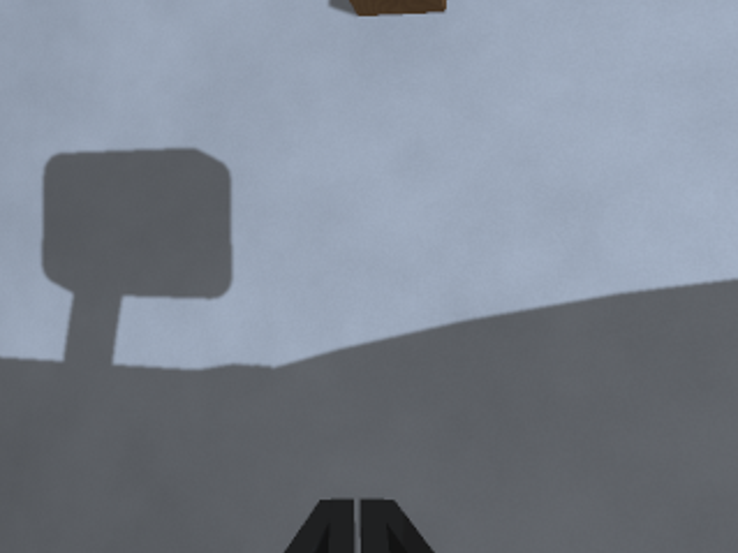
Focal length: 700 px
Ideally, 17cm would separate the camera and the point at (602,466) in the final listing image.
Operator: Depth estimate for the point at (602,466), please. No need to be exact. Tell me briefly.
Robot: I'd estimate 18cm.
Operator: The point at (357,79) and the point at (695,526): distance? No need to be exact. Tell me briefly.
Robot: About 16cm.
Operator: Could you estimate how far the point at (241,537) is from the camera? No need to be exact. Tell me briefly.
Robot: Close to 20cm.
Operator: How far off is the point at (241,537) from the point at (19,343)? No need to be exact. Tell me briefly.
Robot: approx 11cm
